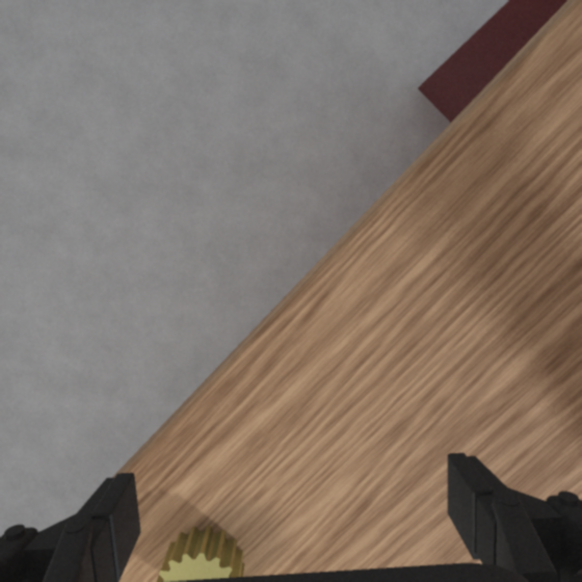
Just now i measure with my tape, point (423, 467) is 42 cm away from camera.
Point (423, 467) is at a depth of 42 cm.
